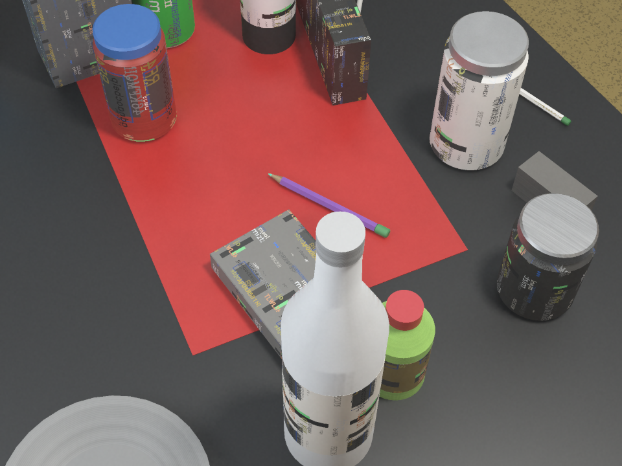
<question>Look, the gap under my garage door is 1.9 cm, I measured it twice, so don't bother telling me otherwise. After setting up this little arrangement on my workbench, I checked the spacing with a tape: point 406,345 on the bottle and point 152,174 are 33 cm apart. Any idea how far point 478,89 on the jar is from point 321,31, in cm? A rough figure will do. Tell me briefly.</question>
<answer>Straight line: 20 cm.</answer>
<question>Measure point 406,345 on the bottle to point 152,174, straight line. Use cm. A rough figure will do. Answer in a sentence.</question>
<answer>It comes to 33 cm.</answer>
